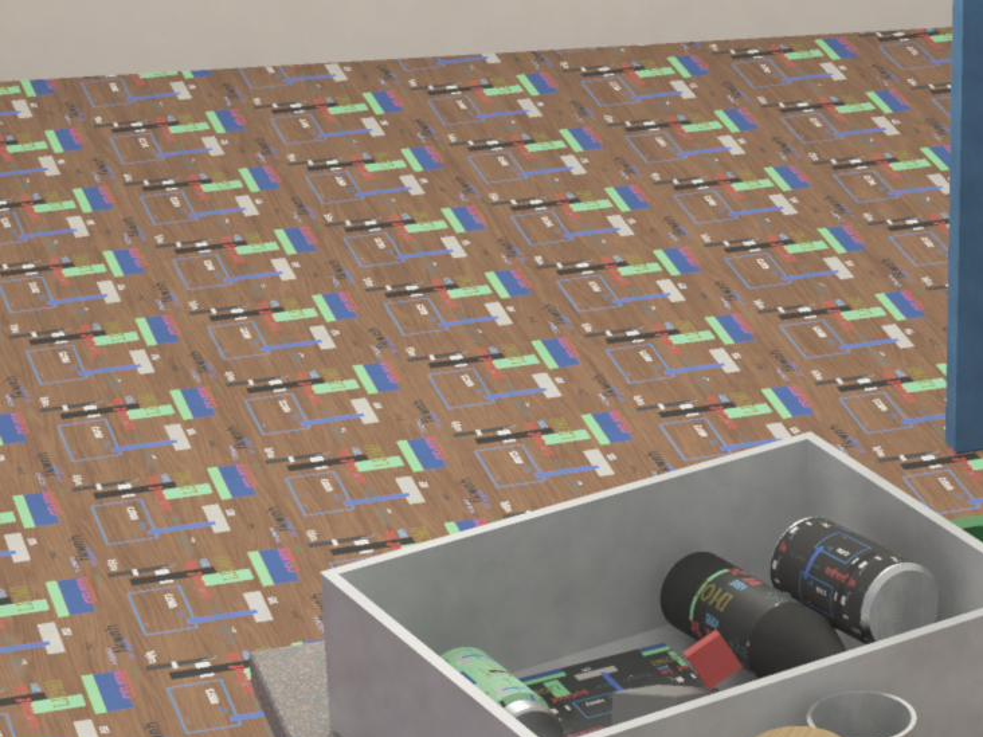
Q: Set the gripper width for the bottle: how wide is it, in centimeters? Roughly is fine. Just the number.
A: 5
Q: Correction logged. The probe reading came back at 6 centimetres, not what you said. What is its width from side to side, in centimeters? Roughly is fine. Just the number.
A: 6
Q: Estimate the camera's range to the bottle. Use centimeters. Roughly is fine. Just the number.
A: 329
